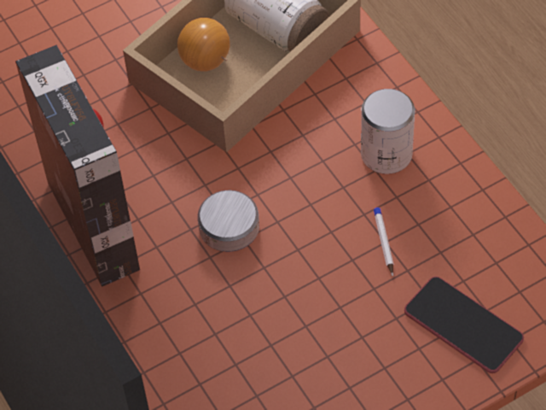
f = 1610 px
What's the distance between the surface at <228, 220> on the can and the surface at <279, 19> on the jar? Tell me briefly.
Roughly 0.33 meters in a straight line.
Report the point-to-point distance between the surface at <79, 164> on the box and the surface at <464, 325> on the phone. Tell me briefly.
Straight line: 0.56 meters.
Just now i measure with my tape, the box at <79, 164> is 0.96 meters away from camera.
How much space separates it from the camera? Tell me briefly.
That's 0.96 meters.
